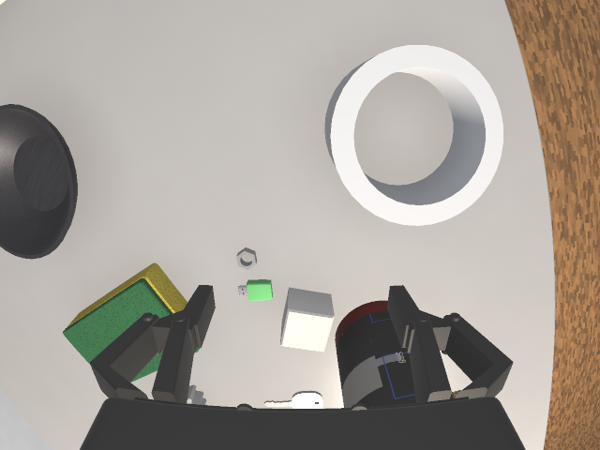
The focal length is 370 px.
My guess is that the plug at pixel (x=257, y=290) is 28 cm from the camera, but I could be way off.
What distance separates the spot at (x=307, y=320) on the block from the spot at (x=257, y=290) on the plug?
4.4 cm.
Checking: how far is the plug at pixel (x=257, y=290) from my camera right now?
26.3 cm.
